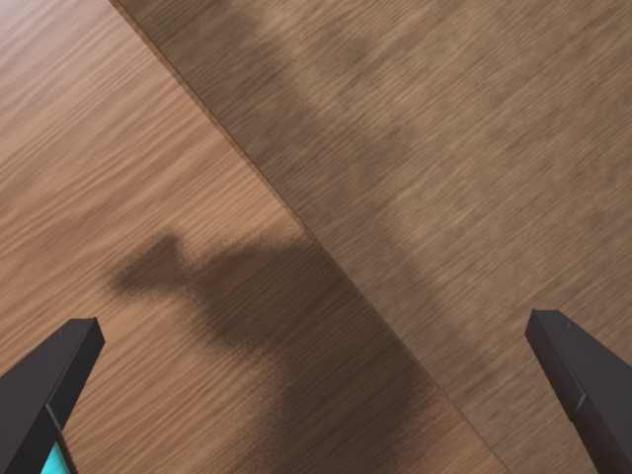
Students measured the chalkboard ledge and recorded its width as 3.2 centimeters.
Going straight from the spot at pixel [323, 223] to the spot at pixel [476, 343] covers 84.9 centimeters.
